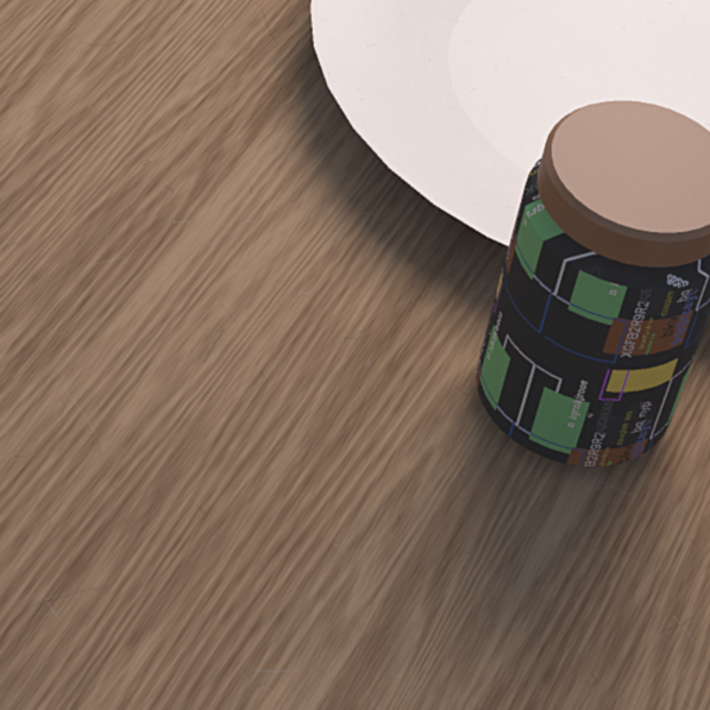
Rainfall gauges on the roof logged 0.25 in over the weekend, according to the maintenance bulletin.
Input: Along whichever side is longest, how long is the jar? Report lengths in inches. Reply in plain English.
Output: The span of the jar along its longest direction is 4.9 in.
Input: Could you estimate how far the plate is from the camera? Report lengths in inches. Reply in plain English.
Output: The plate has a depth from the camera of 37.3 in.
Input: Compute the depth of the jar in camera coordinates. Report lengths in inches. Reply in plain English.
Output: The jar sits 27.8 in from the camera.
